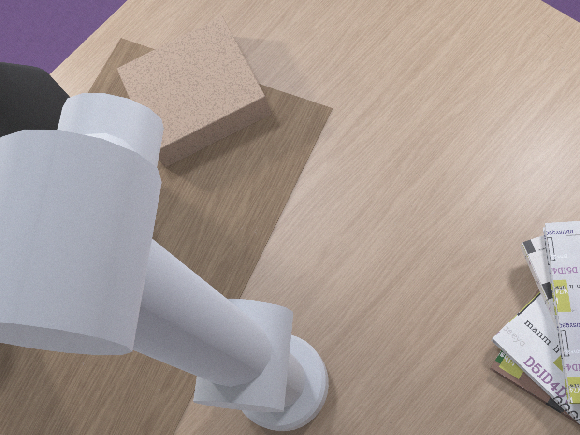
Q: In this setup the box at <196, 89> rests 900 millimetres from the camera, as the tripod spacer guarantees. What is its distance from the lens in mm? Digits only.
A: 900
